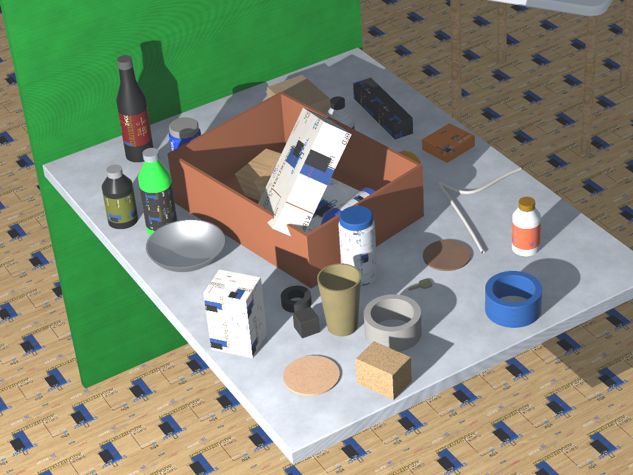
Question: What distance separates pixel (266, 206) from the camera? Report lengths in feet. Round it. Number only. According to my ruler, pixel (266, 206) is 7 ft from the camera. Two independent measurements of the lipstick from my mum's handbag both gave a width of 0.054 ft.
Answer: 7

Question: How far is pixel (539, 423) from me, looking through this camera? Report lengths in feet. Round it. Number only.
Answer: 8

